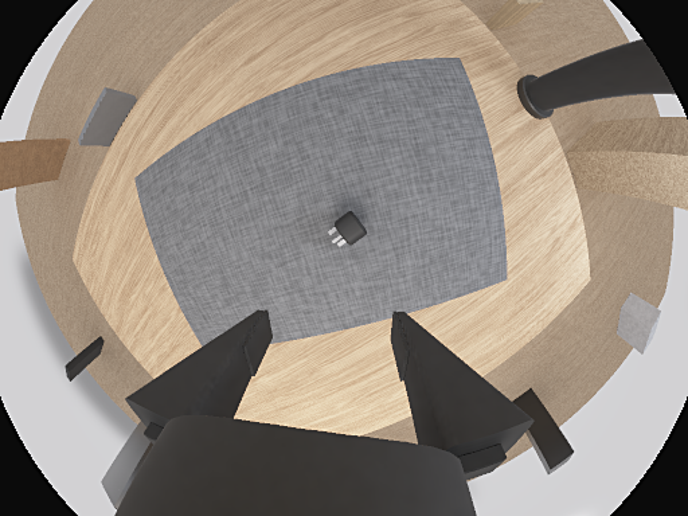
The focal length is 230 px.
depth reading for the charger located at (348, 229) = 30.1 centimeters.
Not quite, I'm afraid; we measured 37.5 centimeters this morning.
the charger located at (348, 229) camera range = 37.5 centimeters.
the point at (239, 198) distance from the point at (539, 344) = 242 centimeters.
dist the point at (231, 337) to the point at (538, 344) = 238.4 centimeters.
